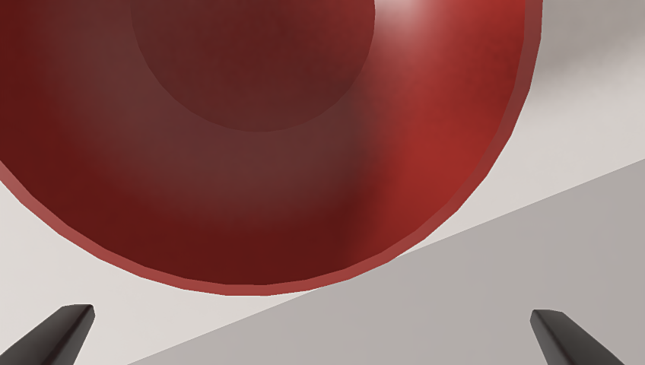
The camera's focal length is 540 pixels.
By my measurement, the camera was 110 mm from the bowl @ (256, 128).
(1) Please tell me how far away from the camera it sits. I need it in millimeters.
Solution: 110 mm
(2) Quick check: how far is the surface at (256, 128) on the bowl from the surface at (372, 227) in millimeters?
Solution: 32 mm
